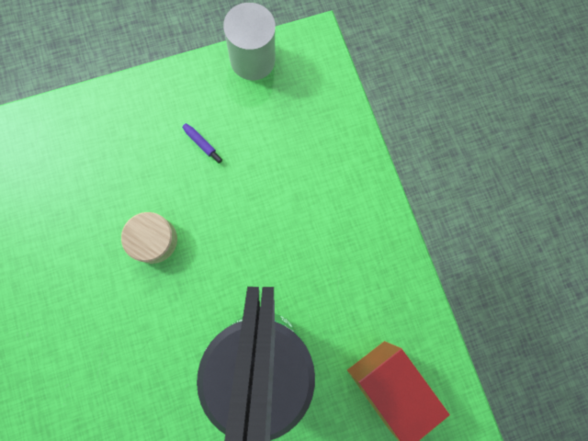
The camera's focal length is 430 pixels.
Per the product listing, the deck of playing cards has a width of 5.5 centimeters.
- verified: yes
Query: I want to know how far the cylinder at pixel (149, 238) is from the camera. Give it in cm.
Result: Approximately 34.4 centimeters.
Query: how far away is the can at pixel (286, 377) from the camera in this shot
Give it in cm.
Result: Approximately 23.5 centimeters.
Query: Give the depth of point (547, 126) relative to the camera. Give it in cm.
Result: Approximately 110.5 centimeters.
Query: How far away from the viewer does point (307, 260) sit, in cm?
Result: Approximately 36.8 centimeters.
